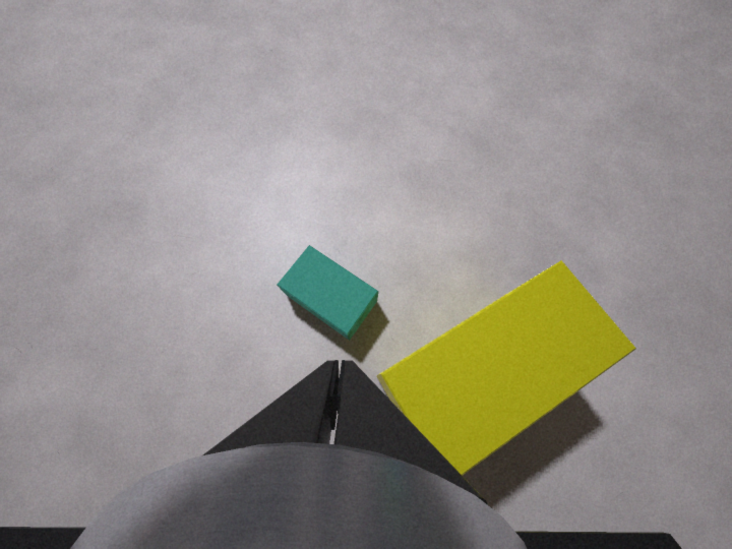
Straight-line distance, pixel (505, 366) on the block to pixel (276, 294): 152 mm.
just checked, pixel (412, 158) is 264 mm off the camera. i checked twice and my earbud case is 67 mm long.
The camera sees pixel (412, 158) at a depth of 264 mm.
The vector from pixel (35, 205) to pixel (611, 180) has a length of 465 mm.
